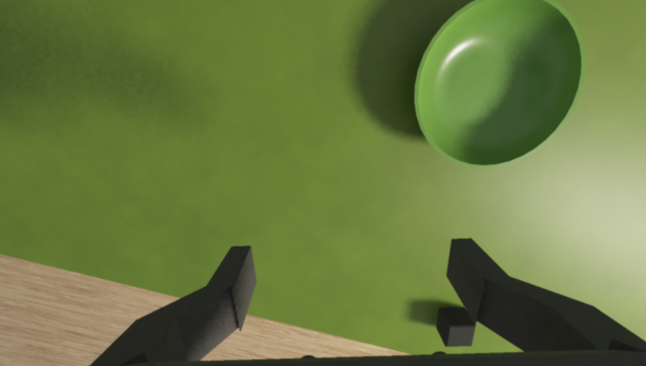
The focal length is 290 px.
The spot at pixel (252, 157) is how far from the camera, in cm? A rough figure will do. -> 26 centimetres
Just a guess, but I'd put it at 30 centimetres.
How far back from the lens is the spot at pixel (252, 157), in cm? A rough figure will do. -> 26 centimetres
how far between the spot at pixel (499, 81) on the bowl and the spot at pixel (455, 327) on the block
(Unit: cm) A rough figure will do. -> 24 centimetres
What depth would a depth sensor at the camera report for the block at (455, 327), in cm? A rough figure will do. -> 30 centimetres
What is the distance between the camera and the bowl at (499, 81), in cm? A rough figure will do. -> 24 centimetres
